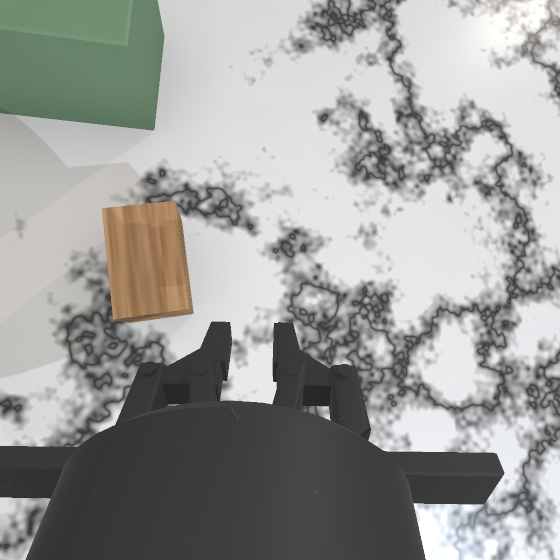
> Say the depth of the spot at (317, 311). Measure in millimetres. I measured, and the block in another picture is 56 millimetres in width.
~233 millimetres
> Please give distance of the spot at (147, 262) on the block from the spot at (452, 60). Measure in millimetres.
~220 millimetres
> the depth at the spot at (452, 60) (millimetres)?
~266 millimetres
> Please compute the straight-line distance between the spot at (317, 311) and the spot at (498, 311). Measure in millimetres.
~105 millimetres
